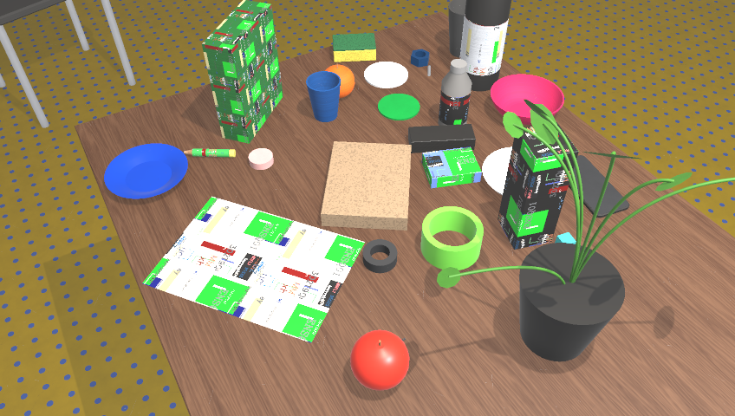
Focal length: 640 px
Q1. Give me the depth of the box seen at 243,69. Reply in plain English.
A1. The camera is separated from the box seen at 243,69 by 115.6 centimetres.

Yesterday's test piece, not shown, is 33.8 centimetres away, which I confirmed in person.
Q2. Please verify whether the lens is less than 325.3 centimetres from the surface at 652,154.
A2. yes

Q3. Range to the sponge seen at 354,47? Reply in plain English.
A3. The camera is separated from the sponge seen at 354,47 by 142.2 centimetres.

